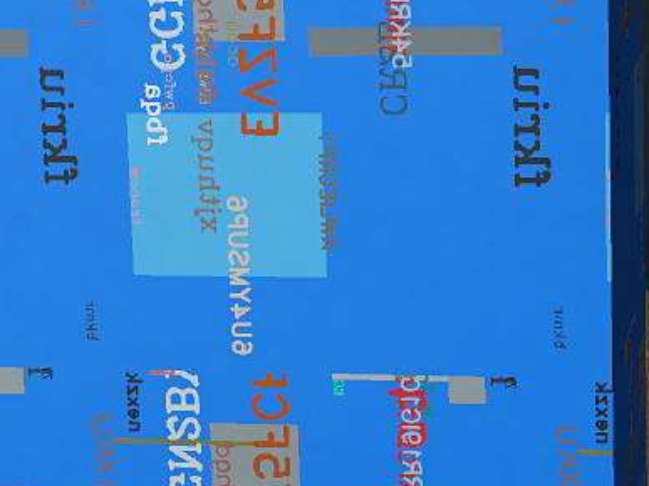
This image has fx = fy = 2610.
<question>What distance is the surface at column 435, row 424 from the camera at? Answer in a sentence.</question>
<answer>The surface at column 435, row 424 sits about 32.6 cm away.</answer>
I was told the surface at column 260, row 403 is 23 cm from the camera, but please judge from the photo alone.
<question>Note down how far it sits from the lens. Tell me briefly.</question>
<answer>Estimated at 33 cm.</answer>
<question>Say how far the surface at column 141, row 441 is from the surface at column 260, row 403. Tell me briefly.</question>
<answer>Roughly 1.7 cm in a straight line.</answer>
